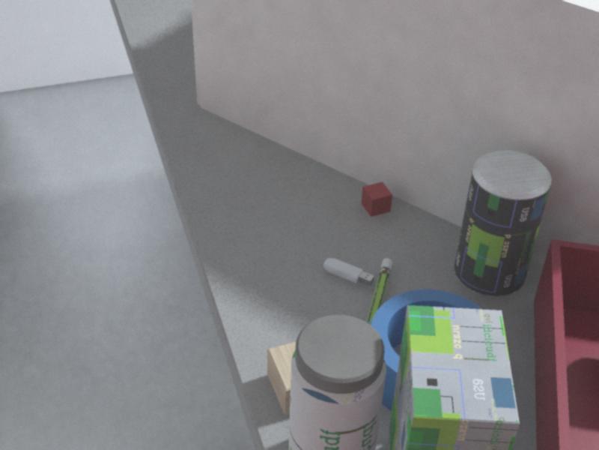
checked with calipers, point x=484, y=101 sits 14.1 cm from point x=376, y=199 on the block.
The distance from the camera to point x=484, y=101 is 73.4 cm.
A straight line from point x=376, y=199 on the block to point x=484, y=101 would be 14.1 cm long.
